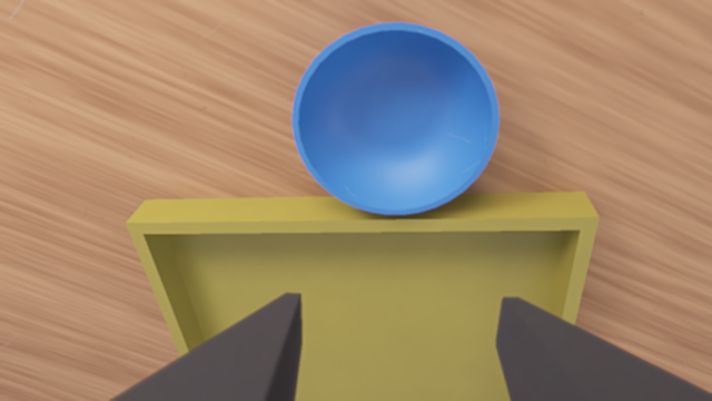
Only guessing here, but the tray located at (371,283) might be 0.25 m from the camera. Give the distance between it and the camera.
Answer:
0.31 m
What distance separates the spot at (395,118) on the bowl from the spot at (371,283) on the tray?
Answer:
0.11 m
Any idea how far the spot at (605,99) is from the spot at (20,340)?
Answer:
0.44 m
